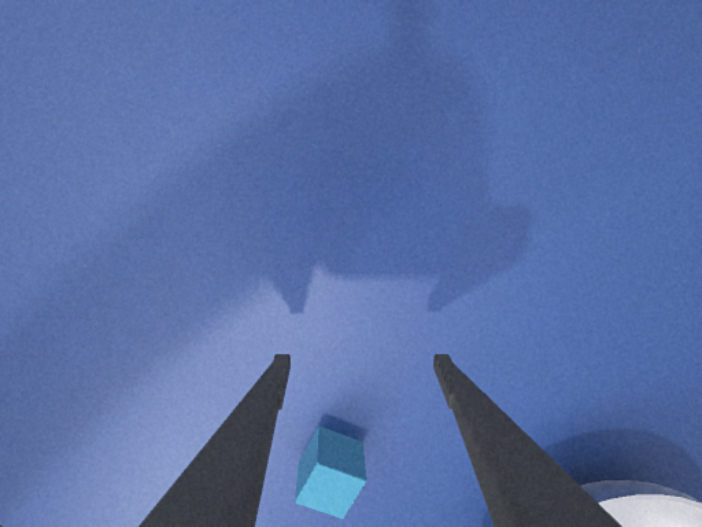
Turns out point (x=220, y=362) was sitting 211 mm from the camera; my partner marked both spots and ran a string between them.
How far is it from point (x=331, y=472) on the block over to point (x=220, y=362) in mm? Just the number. 79
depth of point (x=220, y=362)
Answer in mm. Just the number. 211
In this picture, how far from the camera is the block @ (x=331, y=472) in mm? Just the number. 201
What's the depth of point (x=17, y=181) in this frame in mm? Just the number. 180
